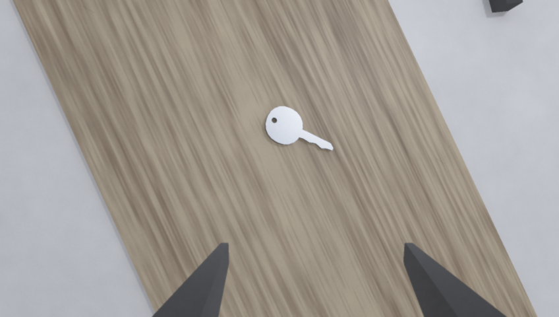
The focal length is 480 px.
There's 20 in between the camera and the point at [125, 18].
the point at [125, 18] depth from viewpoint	20 in
